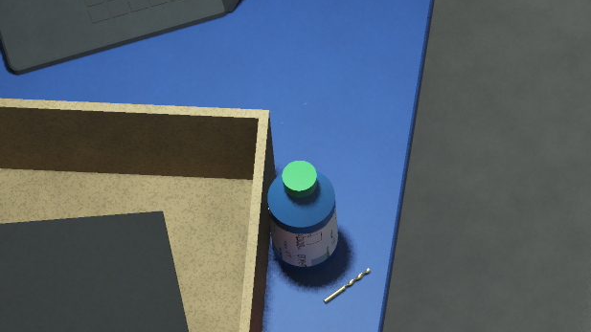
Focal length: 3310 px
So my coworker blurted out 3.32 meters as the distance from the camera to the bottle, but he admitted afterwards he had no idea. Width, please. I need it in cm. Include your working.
Distance from the camera ≈ 292.4 cm
Edge pixels: (269, 220), (335, 214)
Apparent span = sqrt((335 - 269)^2 + (220 - 214)^2) = 66 px
Real span = distance from the camera * apparent span / focal length = 292.4 * 66 / 3310 = 5.8 cm
